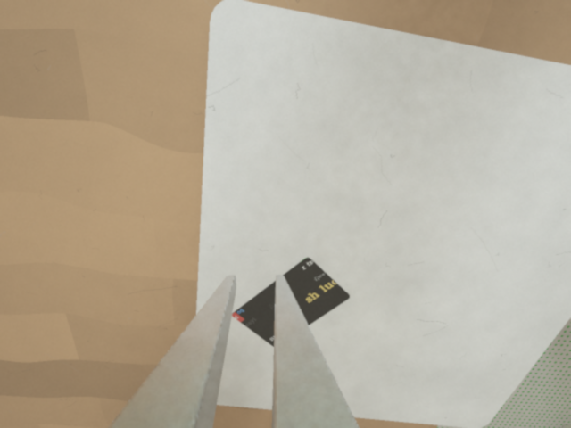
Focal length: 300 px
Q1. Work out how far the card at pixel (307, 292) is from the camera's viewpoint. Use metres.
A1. 0.242 meters

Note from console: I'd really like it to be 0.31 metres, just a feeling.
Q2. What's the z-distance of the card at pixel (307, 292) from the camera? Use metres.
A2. 0.242 meters

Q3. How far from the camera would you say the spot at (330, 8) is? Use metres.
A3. 0.161 meters

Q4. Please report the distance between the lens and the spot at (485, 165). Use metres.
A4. 0.198 meters

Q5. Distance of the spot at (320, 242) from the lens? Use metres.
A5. 0.223 meters

